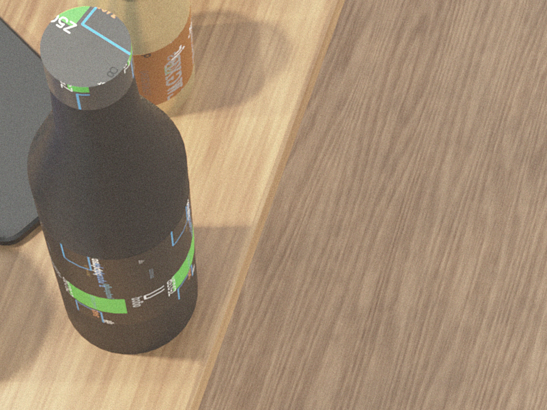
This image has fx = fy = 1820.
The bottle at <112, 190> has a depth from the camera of 65.6 cm.
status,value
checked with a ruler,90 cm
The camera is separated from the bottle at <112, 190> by 90 cm.
